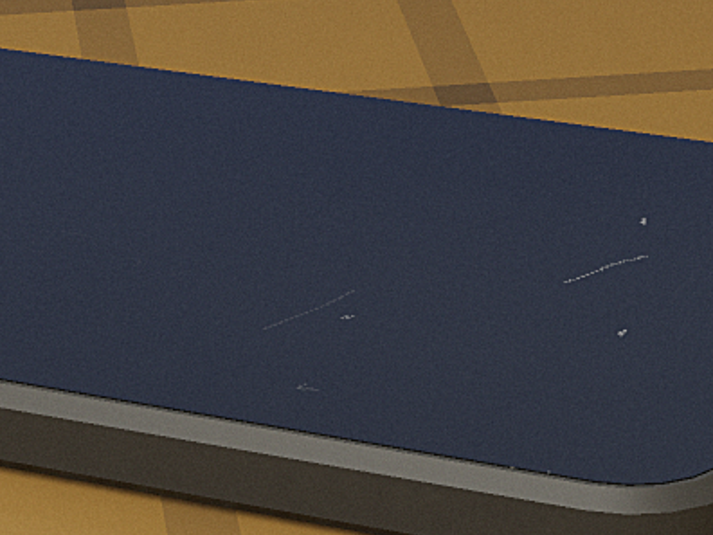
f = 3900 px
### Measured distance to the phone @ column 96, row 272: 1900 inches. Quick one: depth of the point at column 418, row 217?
about 14.4 inches

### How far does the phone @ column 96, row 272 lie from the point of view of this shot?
That 1900 inches doesn't fit this picture. I'd estimate 14 inches.

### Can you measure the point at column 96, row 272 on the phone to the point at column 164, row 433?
about 1.2 inches

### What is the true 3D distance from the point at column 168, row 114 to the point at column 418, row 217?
about 1.4 inches

